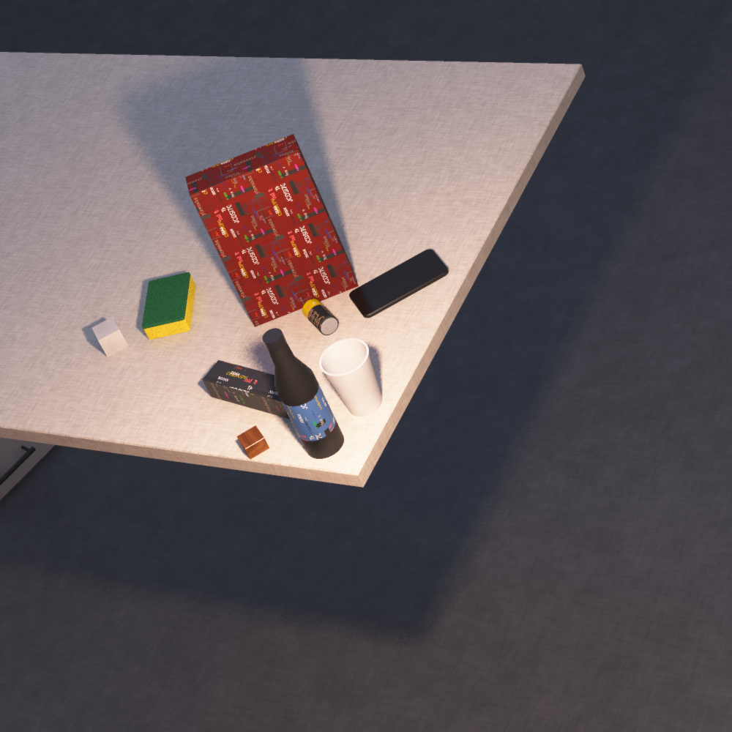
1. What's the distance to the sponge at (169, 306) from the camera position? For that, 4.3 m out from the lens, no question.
4.3 m
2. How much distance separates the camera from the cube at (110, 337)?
4.29 m
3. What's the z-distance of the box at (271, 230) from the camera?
4.09 m
